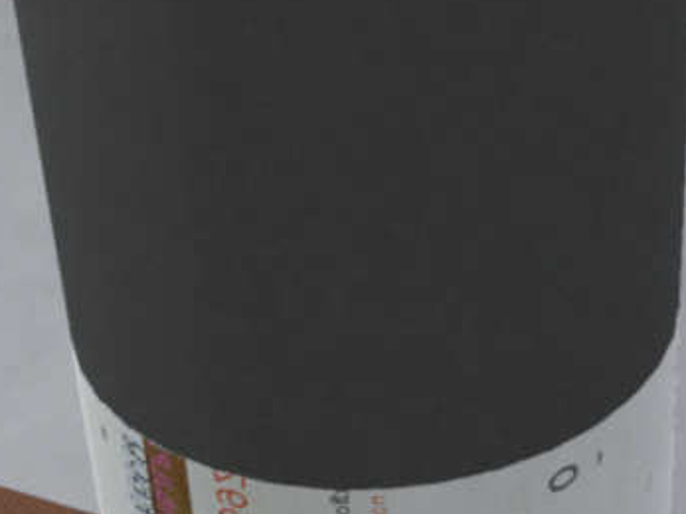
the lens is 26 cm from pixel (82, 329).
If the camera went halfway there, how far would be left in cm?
13 cm
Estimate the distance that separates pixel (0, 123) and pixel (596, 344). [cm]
170.5 cm
